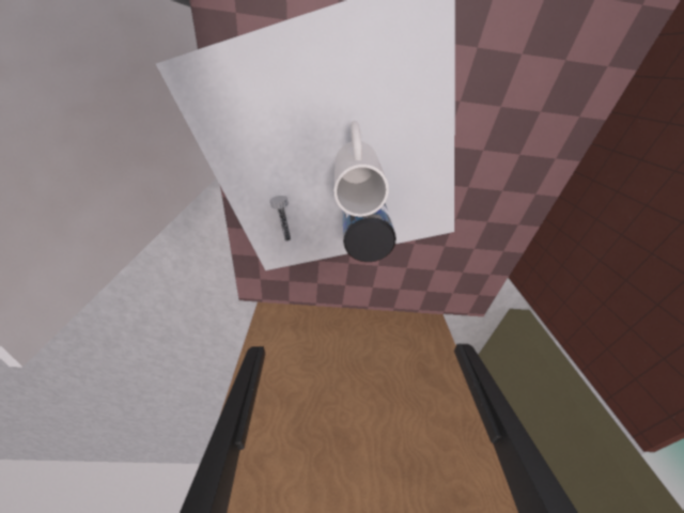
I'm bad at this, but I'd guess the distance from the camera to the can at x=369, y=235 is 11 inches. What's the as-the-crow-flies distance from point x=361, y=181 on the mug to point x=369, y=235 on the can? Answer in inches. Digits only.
4
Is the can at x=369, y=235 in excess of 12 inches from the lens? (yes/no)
yes
